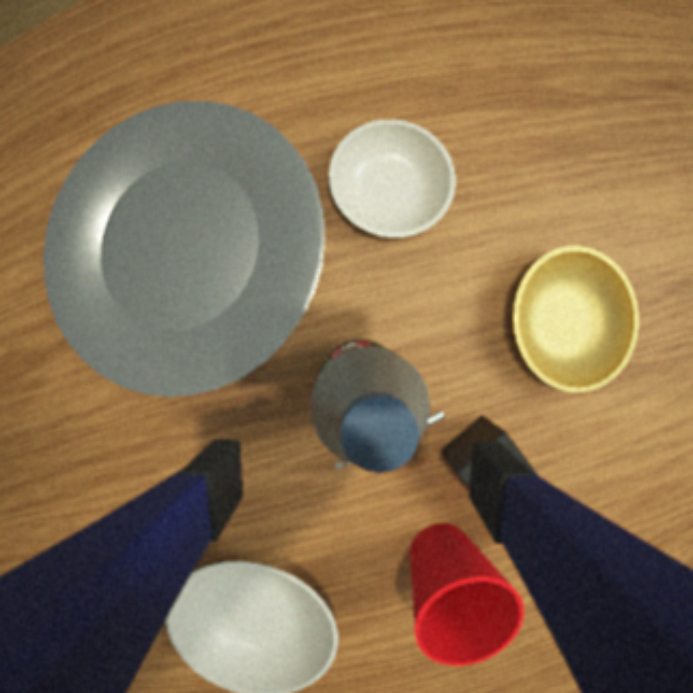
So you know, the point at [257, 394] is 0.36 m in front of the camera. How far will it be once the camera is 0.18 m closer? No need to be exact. 0.18 m
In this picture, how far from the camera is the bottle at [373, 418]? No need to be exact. 0.18 m
